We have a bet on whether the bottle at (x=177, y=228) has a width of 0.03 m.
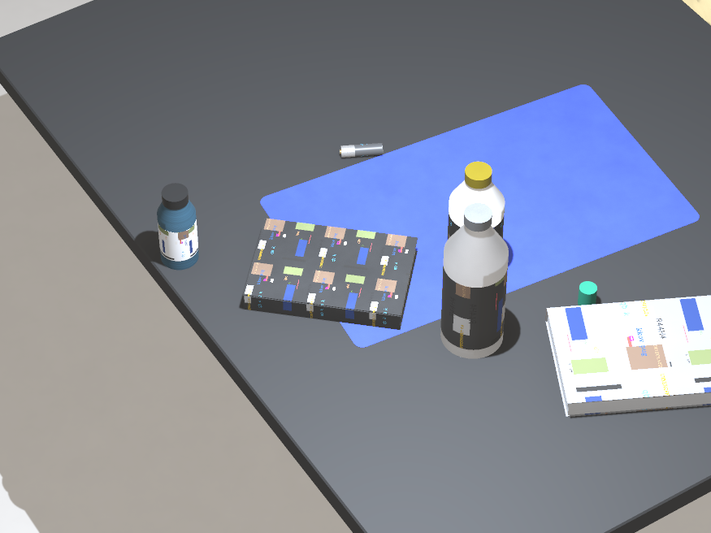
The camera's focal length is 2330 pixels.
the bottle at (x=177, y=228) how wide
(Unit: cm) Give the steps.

Distance ≈ 263.3 cm
Edges: (158, 227), (196, 224)
Size in pixels = √((196 - 158)² + (227 - 224)²) = 38 px
Physical size = distance · size in pixels / focal length = 263.3 · 38 / 2330 = 4.3 cm
